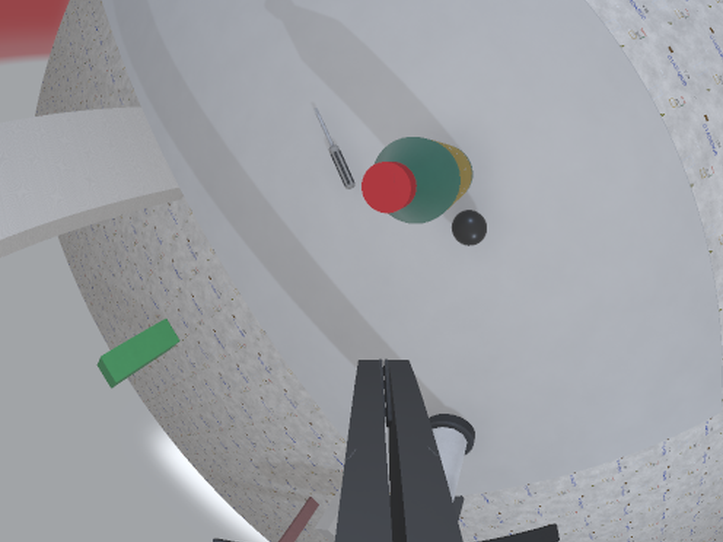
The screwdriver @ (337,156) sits 38.8cm from the camera.
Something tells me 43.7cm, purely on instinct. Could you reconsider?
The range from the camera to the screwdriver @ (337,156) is 38.8cm.
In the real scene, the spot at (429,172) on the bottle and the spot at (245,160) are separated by 35.4cm, point to point.
